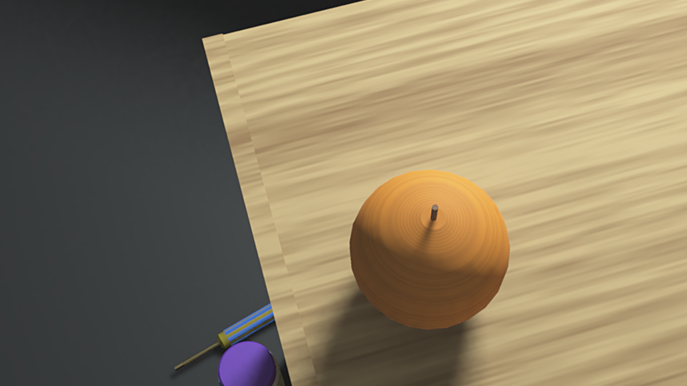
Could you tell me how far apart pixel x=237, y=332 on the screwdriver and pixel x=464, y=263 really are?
About 66.1 centimetres

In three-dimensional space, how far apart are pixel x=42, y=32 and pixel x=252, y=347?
About 56.5 centimetres

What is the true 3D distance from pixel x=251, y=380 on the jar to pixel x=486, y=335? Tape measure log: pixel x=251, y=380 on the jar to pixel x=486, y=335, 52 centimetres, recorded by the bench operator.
52 centimetres

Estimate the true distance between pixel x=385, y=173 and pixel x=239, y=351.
About 50.3 centimetres

